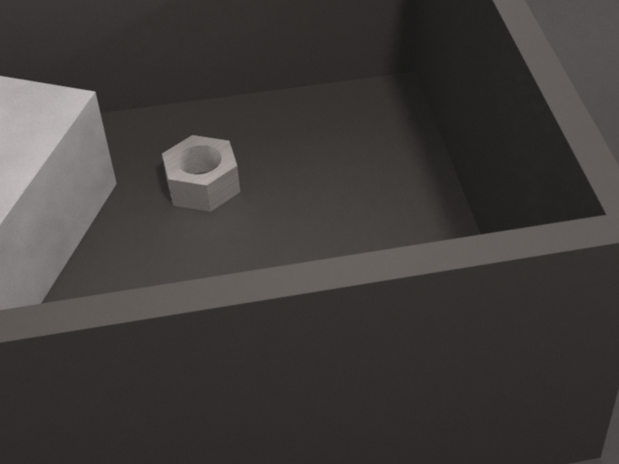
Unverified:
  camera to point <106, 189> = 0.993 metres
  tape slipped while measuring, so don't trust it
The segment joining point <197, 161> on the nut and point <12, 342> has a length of 0.228 metres.
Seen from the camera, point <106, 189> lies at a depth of 0.509 metres.
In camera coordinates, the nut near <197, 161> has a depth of 0.518 metres.
